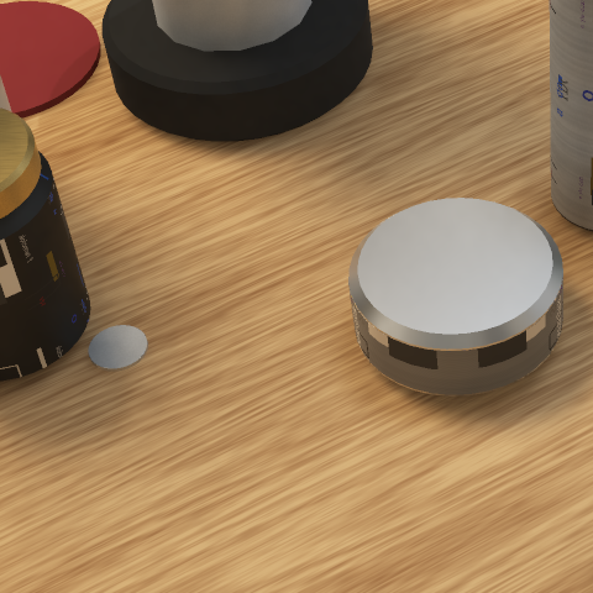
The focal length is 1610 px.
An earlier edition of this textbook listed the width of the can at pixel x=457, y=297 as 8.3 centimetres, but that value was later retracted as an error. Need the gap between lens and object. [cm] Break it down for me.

Actual size ≈ 8.2 cm
Edge pixels: (351, 297), (562, 297)
Size in the image = 562 - 351 = 211 px
Depth = focal length × actual size / size in the image = 1610 × 8.2 / 211 = 62.6 cm
